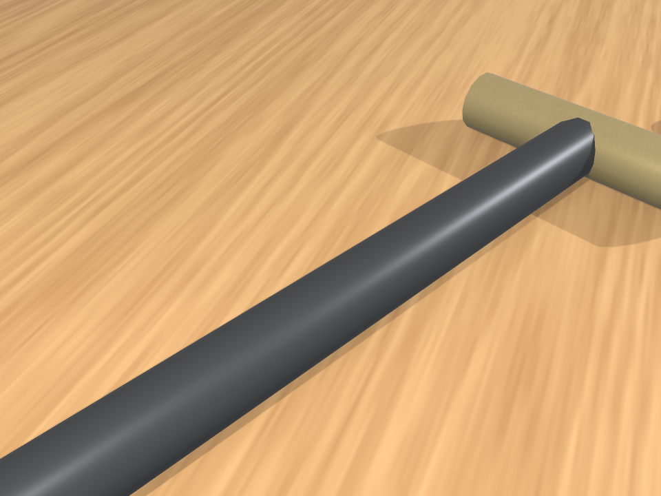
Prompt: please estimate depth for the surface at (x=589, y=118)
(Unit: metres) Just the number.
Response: 0.288

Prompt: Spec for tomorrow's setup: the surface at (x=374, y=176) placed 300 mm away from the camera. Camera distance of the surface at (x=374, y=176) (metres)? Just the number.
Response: 0.302

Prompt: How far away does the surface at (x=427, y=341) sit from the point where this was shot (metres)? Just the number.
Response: 0.224

